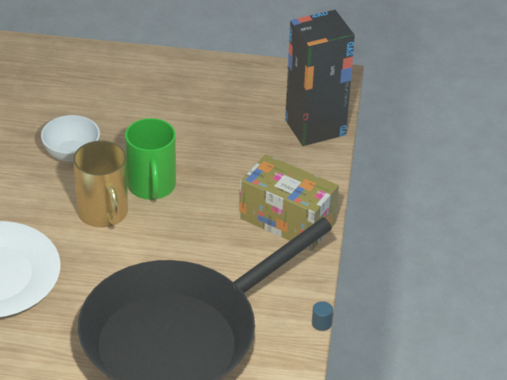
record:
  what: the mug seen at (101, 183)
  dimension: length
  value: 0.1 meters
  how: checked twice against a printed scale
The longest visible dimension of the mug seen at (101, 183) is 0.1 meters.
